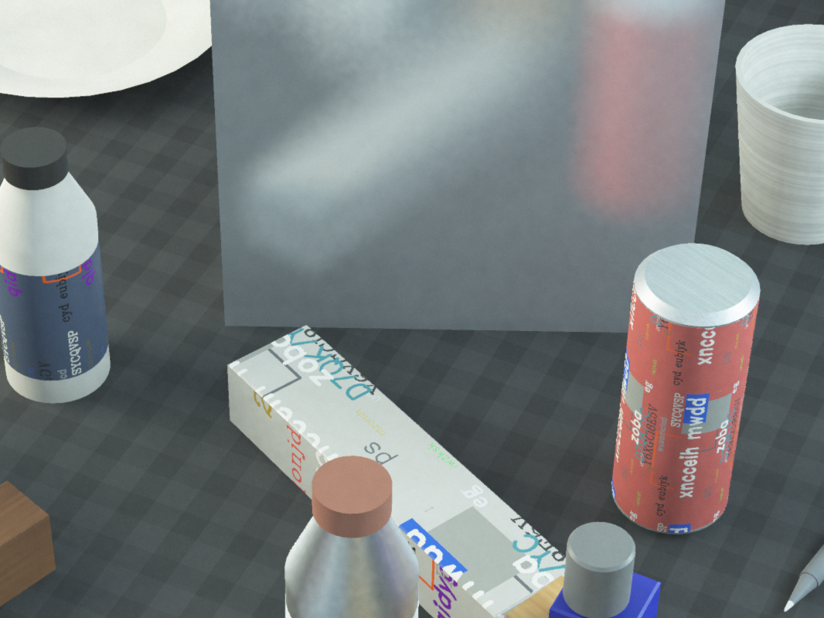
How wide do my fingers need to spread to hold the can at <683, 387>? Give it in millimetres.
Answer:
52 mm.
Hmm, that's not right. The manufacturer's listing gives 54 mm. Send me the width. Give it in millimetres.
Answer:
54 mm.
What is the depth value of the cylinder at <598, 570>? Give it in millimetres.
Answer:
889 mm.
